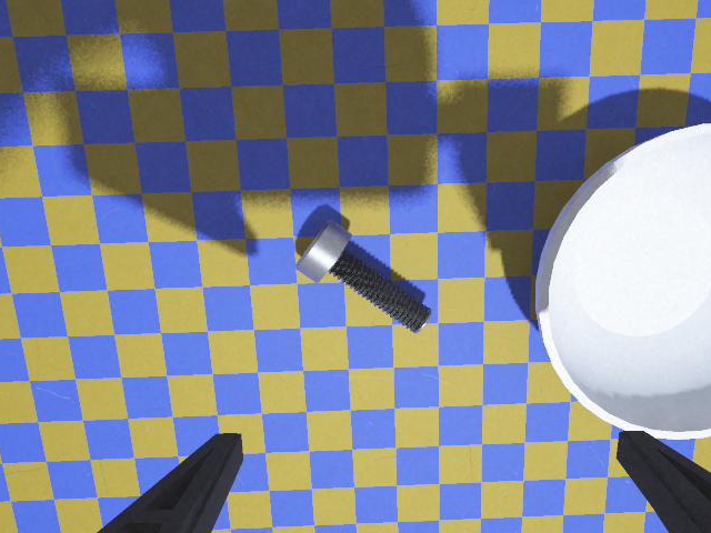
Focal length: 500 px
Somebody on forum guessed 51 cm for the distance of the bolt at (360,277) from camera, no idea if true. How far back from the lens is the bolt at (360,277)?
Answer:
Around 18.7 cm.
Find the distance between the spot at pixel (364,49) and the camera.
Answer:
Around 18.4 cm.
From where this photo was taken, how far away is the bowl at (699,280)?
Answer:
Around 19.4 cm.
